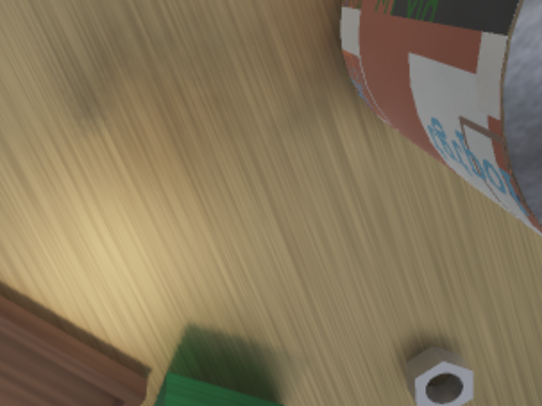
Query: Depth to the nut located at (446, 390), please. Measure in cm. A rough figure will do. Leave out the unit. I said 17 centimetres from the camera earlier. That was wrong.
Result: 24
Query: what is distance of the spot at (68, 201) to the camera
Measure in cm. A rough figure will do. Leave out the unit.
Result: 20
